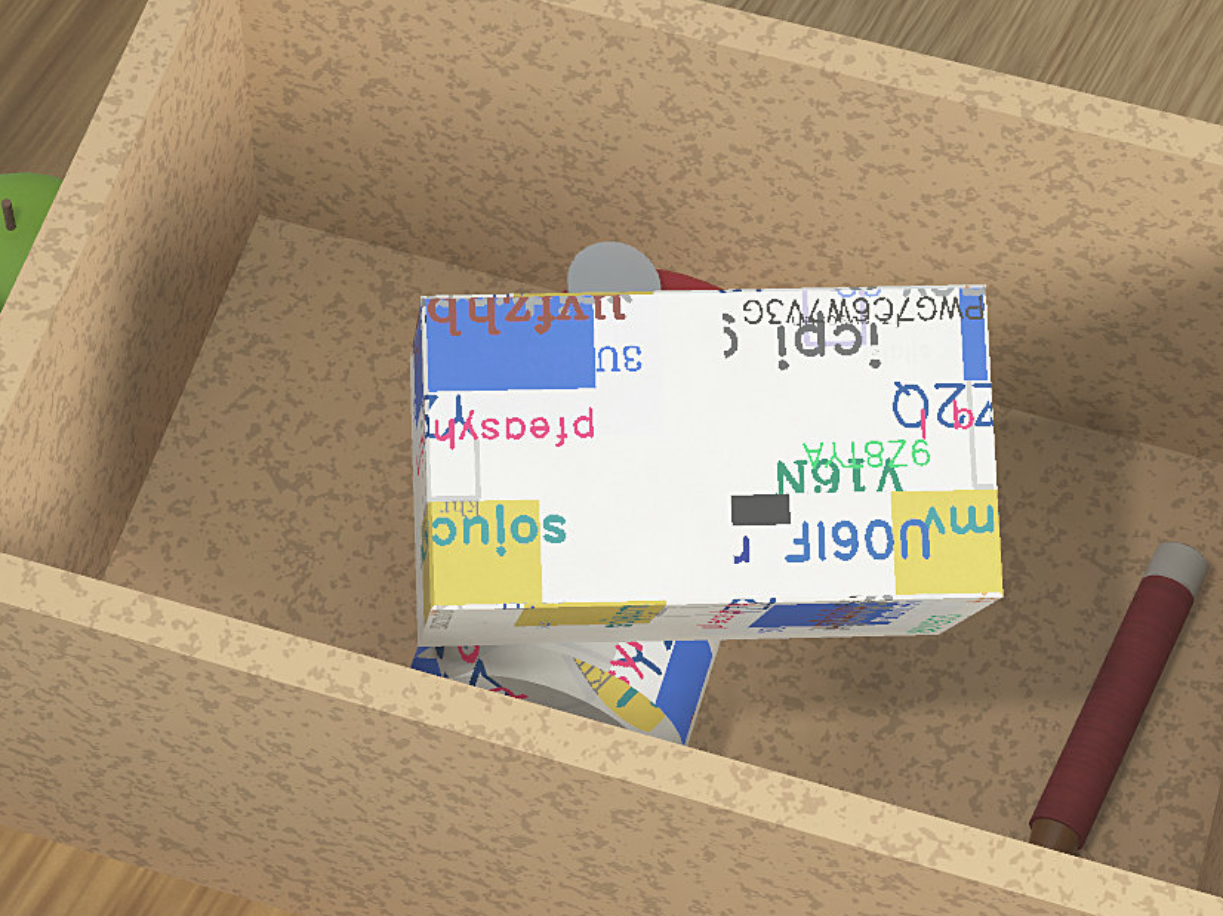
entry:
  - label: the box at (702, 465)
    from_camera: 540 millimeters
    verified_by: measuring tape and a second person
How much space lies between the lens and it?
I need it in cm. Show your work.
Distance = 54.0 cm, as given
So the depth is 54.0 cm.
